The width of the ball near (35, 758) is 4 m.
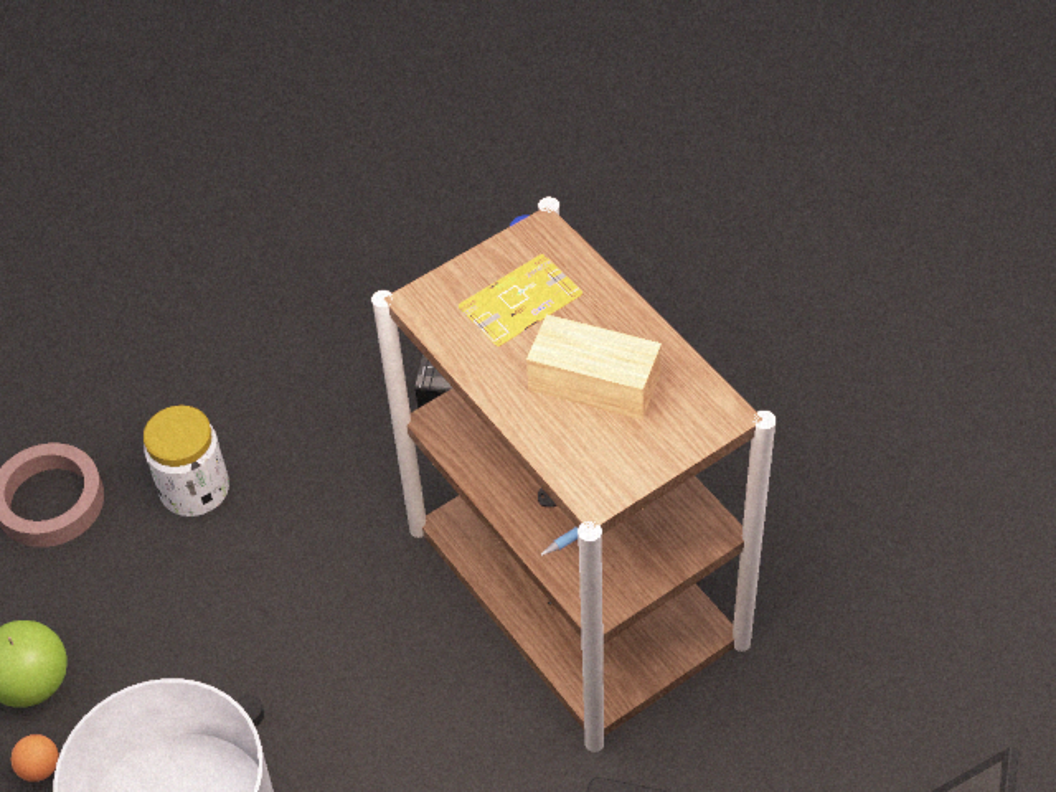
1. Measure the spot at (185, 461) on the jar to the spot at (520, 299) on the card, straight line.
about 41 centimeters
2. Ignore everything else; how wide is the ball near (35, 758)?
I think there's been a mix-up: it looks like 4 centimeters, not 4 m.
